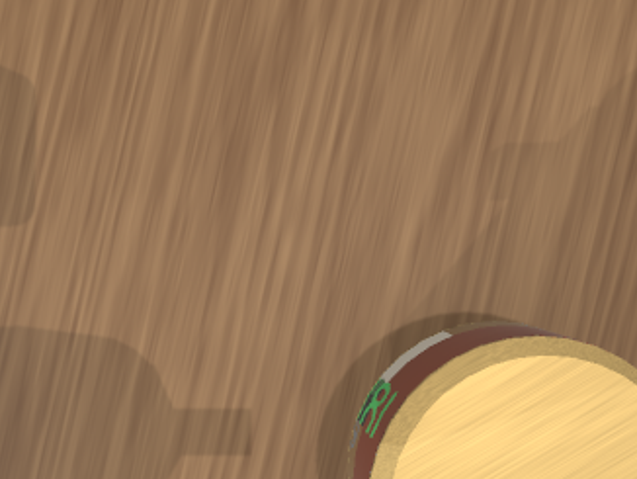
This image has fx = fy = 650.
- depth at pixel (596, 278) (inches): 8
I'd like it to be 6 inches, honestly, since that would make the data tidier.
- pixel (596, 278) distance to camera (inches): 8
